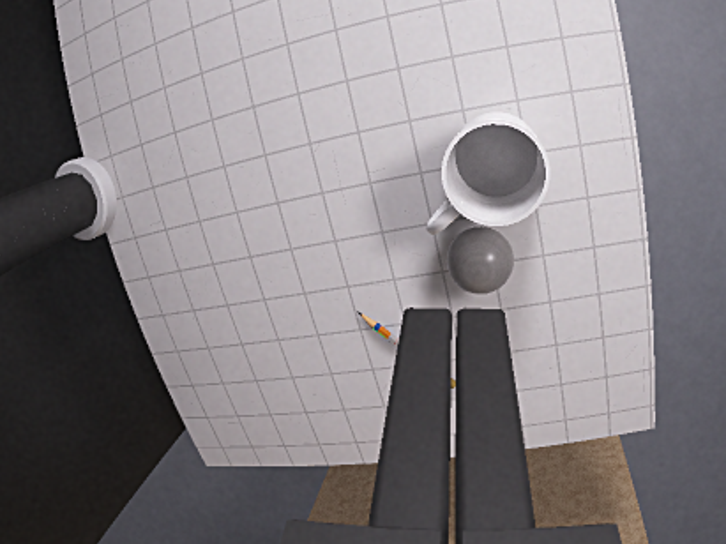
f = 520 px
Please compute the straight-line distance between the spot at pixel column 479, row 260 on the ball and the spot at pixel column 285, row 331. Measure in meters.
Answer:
The distance is about 0.229 metres.
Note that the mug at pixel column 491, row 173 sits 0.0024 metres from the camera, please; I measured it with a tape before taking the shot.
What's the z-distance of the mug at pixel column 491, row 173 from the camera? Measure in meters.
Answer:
About 0.423 metres, going by the photo. Is 0.0024 metres a typo?
